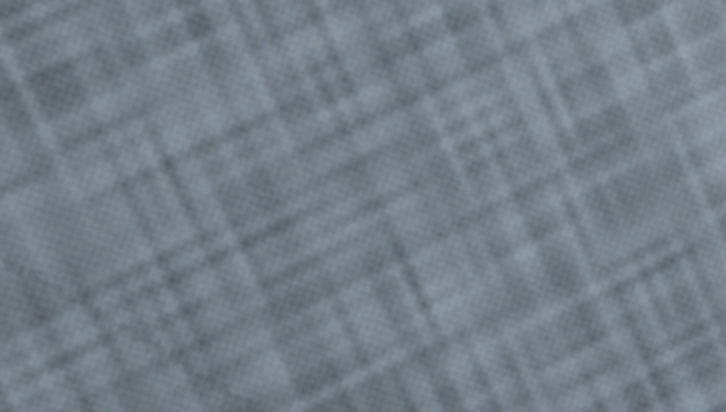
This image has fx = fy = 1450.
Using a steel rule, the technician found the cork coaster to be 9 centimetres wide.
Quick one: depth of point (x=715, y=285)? 13.9 centimetres
